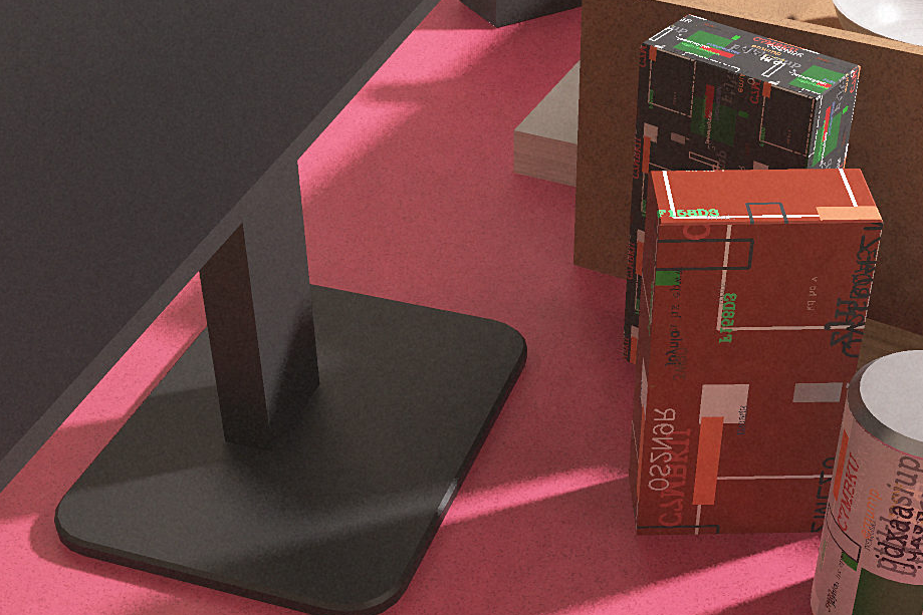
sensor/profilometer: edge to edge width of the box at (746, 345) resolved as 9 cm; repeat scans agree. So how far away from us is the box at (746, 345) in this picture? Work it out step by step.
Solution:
Actual size ≈ 9.0 cm (your figure)
Edges: (637, 344), (858, 359)
Apparent size = √((858 - 637)² + (359 - 344)²) = 222 px
Focal length ≈ 1470 px
Depth = focal length · actual size / apparent size = 1470 · 9.0 / 222 = 59.6 cm
